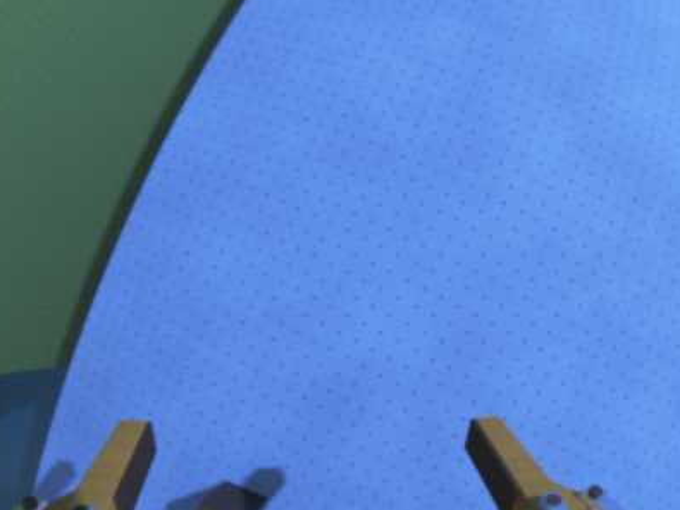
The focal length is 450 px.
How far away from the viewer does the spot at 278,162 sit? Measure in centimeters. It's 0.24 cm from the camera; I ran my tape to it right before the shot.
About 27.4 cm, going by the photo. Is 0.24 cm a typo?
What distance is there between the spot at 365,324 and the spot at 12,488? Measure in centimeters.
About 190.1 cm.
